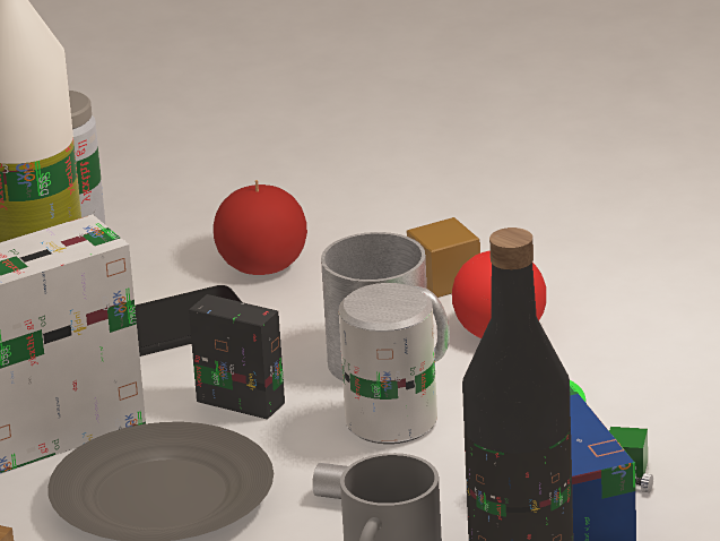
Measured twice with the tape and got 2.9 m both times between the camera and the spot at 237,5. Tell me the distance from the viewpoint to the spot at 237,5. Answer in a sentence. It's 2.9 m away.
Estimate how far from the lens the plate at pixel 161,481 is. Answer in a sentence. It's 2.2 m away.
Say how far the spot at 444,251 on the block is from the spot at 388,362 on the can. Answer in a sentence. It comes to 0.2 m.
